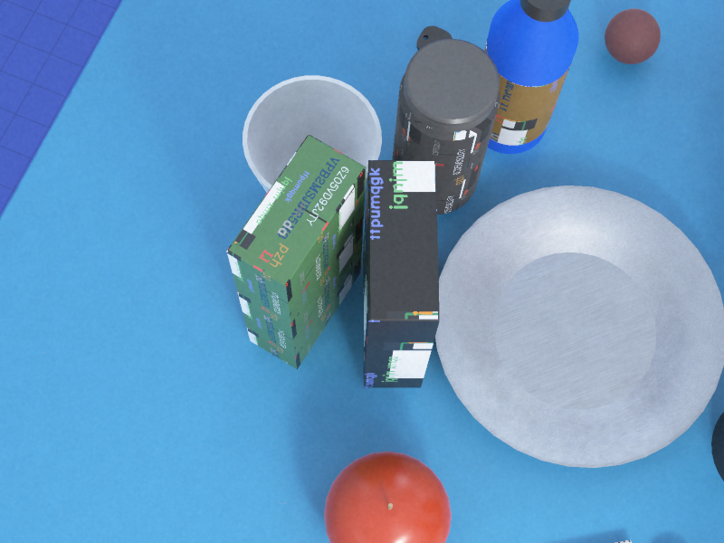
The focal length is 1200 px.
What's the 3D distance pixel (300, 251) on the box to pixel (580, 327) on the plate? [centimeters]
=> approx. 25.7cm
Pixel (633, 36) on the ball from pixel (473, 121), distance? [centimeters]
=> approx. 20.5cm
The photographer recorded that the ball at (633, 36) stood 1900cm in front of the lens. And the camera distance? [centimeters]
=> About 85.2cm, going by the photo. Is 1900cm a typo?
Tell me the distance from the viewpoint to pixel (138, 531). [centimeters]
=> approx. 77.1cm
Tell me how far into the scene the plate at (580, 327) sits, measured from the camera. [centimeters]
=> approx. 81.6cm
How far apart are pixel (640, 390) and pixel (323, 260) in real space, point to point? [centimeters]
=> approx. 25.1cm
